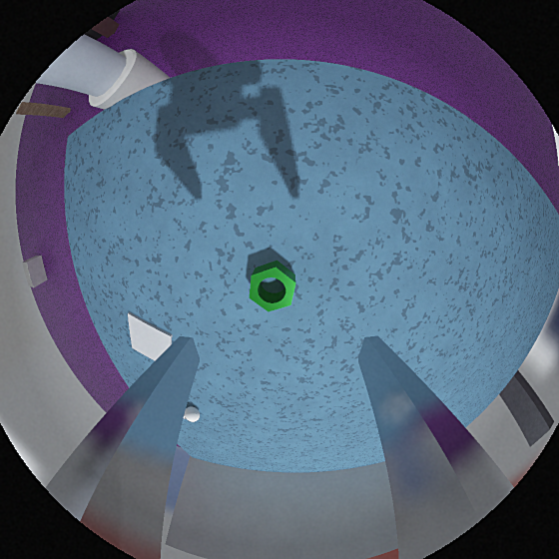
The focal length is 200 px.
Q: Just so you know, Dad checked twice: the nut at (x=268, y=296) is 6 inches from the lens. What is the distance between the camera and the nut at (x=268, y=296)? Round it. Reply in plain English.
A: I'll go with the given 6 inches.
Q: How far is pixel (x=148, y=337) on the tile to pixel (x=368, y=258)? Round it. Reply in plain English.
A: It comes to 10 inches.
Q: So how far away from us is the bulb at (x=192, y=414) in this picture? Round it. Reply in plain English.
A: That's 9 inches.
